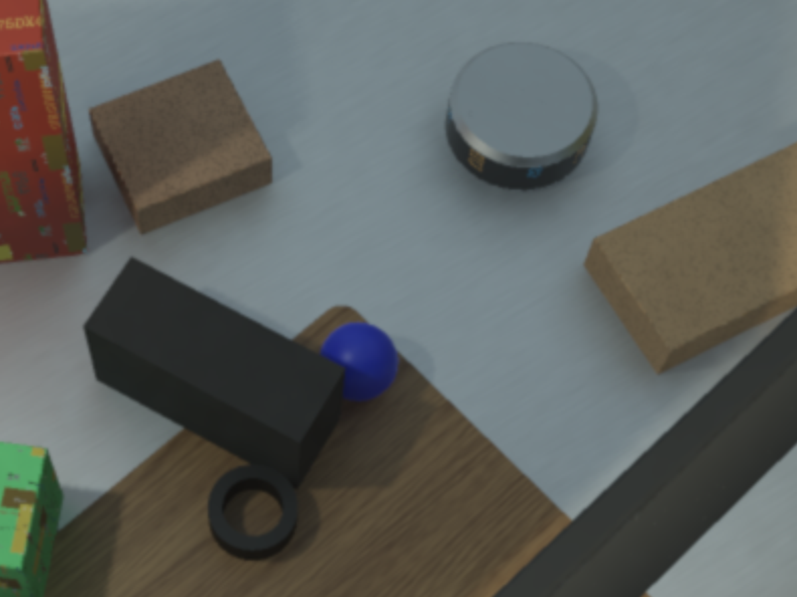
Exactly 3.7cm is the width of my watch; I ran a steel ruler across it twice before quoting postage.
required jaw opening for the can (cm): 8.5
